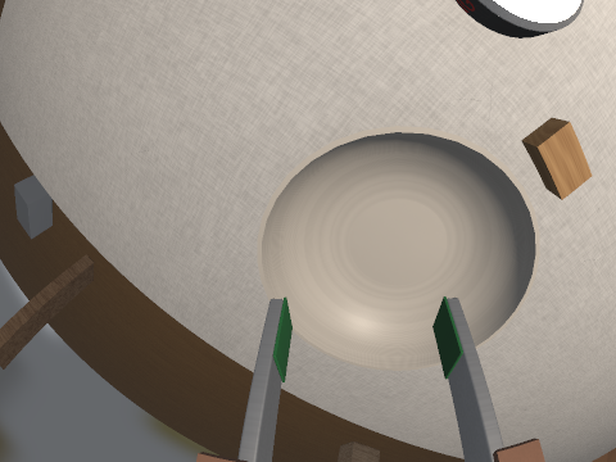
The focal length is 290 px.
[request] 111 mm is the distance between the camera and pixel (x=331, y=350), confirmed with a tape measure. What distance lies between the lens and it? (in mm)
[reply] 111 mm
